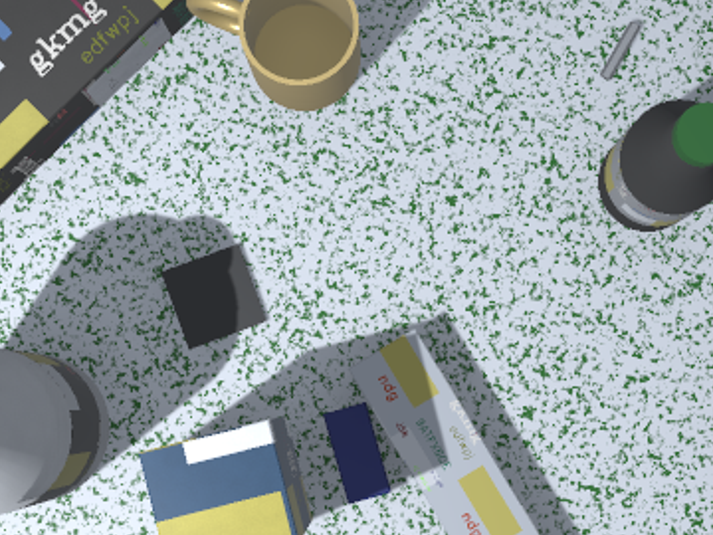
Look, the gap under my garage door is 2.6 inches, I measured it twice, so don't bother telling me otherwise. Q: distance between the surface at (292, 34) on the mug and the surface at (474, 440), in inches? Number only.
10.6
